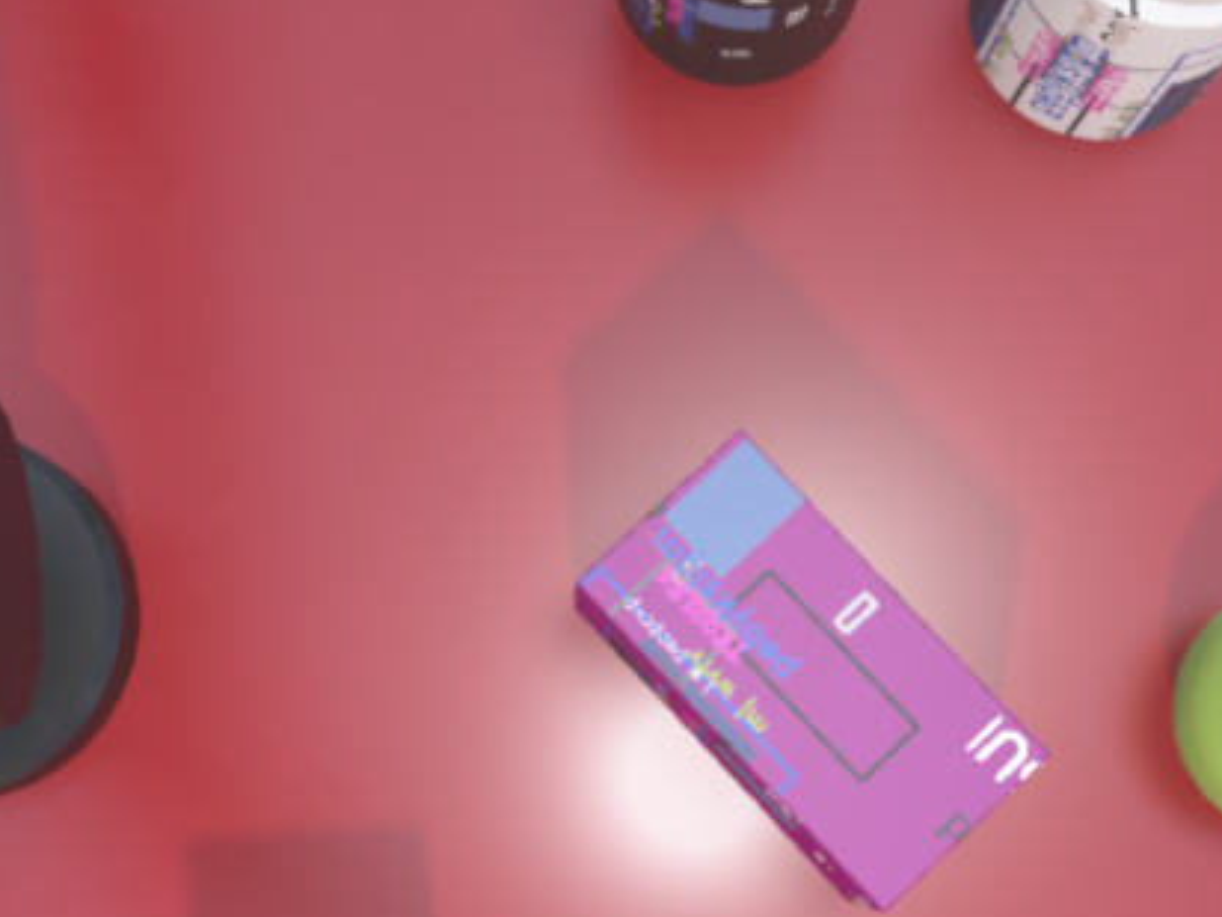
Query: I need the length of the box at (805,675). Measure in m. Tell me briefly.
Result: around 0.123 m
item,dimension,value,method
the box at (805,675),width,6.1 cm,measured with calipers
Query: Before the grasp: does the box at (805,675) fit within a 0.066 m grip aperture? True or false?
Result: true
